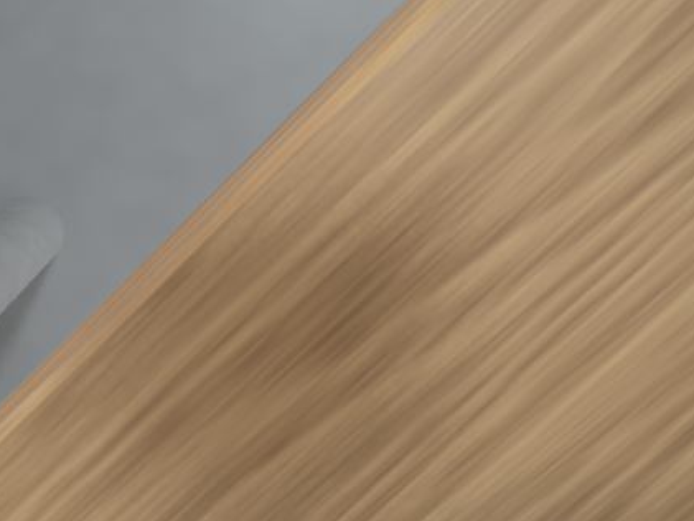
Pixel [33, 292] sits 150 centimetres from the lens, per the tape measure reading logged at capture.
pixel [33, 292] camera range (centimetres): 150
